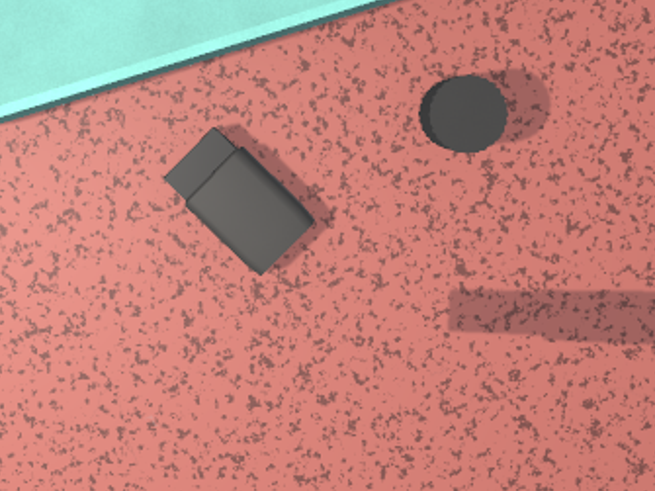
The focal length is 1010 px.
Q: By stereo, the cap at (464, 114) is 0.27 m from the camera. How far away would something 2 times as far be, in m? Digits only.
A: 0.54
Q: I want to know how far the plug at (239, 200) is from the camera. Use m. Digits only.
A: 0.29
